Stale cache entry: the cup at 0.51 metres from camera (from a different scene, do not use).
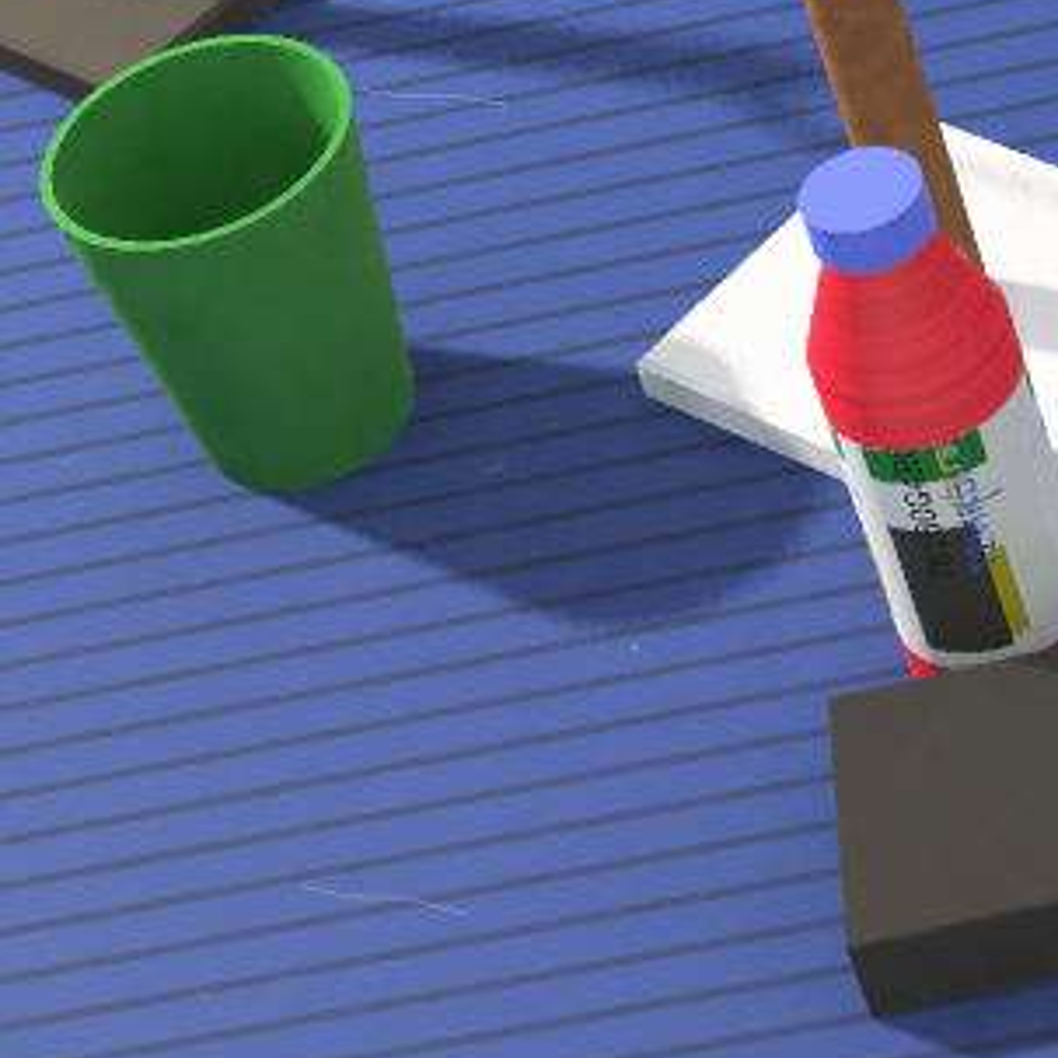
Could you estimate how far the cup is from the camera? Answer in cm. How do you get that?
Real size: about 7.2 cm
Opposite edges: (134, 338), (368, 186)
Apparent size = sqrt((368 - 134)^2 + (338 - 186)^2) = 279 px
Focal length: about 6230 px
Distance from the camera = focal length * real size / apparent size = 6230 * 7.2 / 279 = 160.8 cm
